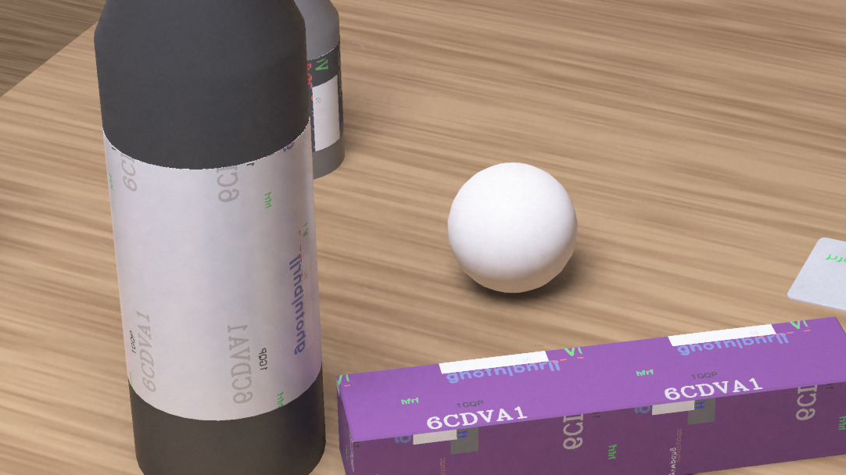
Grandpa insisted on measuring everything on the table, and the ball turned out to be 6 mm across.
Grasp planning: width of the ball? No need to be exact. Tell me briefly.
About 6 cm, going by the photo. Is 6 mm a typo?
